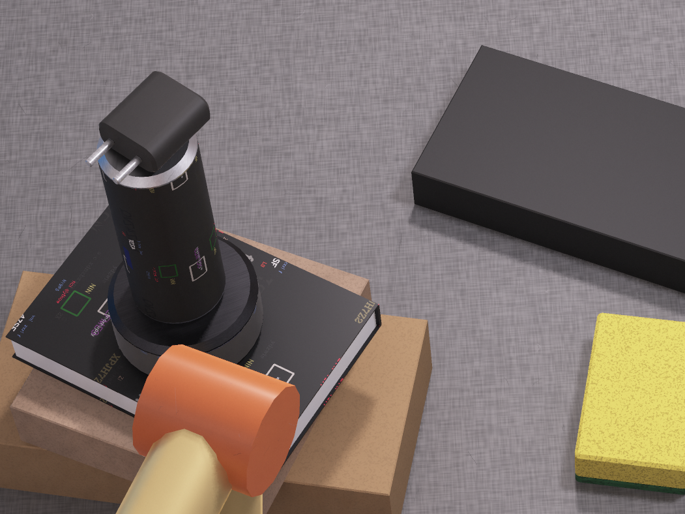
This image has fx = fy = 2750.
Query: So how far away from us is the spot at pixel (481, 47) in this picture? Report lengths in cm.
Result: 177
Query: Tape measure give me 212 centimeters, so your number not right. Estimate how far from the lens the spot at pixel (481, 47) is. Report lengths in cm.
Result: 212
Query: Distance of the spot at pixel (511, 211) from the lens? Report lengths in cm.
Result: 204
